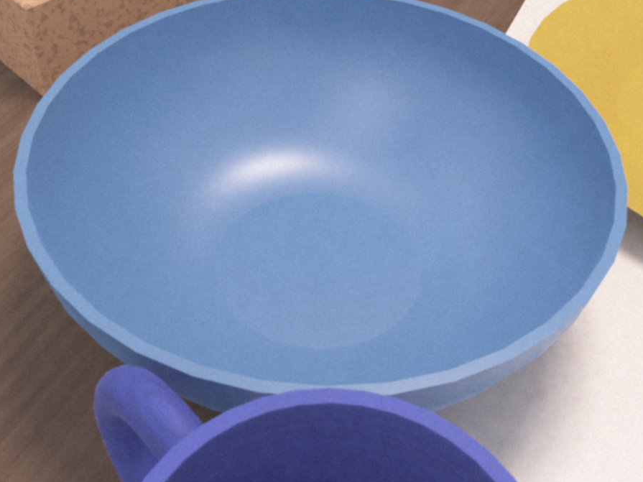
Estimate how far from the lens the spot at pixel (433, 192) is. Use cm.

29.1 centimeters.

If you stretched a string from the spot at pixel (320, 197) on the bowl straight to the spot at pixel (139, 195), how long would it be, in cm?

5.8 centimeters.

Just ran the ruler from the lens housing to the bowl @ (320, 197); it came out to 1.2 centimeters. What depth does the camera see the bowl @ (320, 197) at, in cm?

I think there's been a mix-up: it looks like 29.3 centimeters, not 1.2 centimeters.

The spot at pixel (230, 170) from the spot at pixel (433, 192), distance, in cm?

6.7 centimeters.

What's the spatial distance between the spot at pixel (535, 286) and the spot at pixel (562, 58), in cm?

12.4 centimeters.

